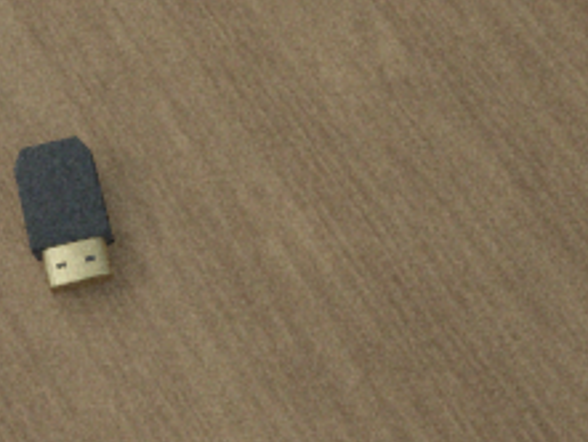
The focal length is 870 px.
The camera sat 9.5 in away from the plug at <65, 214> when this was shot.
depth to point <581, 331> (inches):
9.8
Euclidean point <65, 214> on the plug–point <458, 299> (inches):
4.5
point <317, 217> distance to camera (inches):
10.2
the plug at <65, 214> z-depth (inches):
9.5
